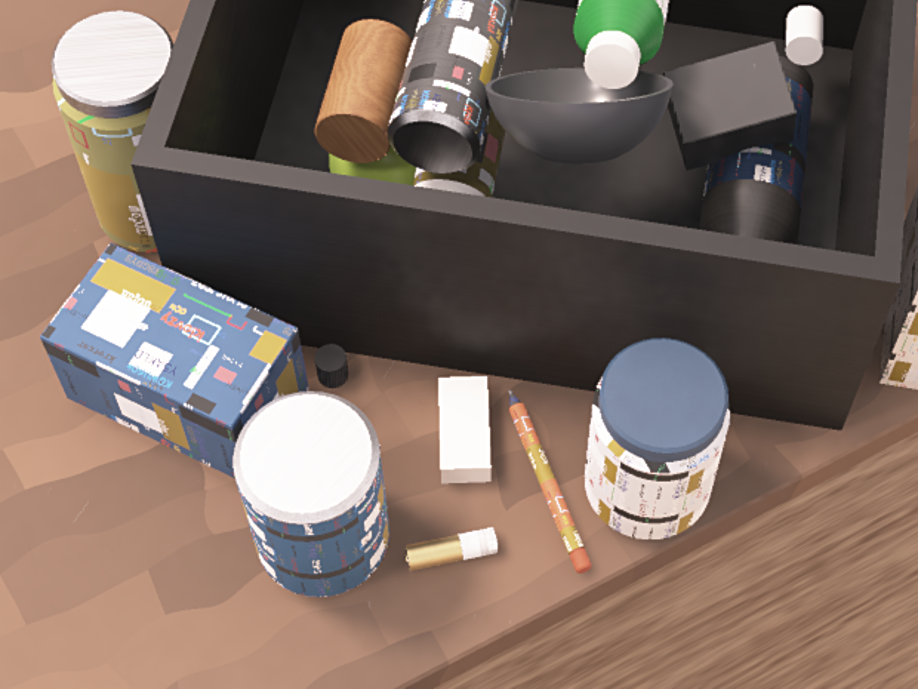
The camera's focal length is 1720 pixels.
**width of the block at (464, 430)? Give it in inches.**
1.1 inches

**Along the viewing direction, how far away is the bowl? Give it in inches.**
36 inches

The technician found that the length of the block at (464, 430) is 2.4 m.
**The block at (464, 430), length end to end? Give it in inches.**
I think there's been a mix-up: it looks like 2.4 inches, not 2.4 m.

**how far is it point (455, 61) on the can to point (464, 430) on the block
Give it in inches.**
8.3 inches

